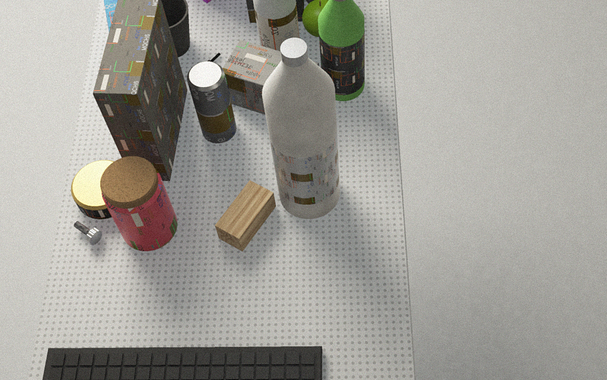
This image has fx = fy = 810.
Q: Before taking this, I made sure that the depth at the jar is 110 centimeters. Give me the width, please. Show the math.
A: Depth = 110.0 cm (your figure)
Edges: (112, 216), (165, 190)
Span in pixels = √((165 − 112)² + (216 − 190)²) = 59 px
Physical span = depth × span in pixels ÷ focal length = 110.0 × 59 ÷ 810 = 8.0 cm
